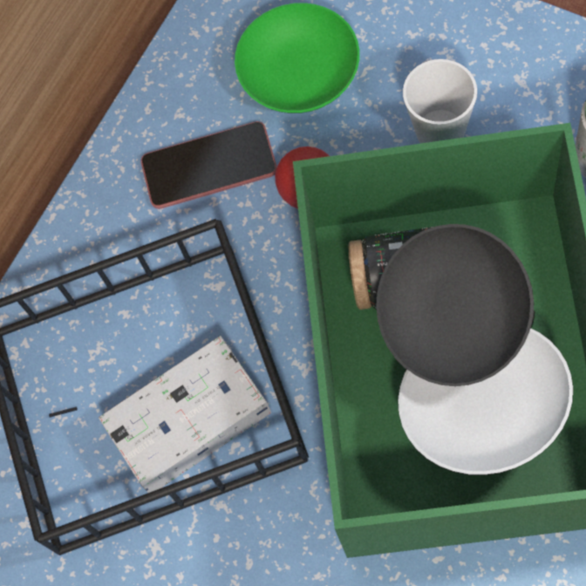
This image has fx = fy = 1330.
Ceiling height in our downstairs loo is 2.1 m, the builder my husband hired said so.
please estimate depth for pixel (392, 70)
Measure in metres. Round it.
1.7

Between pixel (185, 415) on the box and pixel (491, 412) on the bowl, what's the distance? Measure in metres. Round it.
0.3

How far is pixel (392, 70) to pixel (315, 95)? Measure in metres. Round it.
0.1

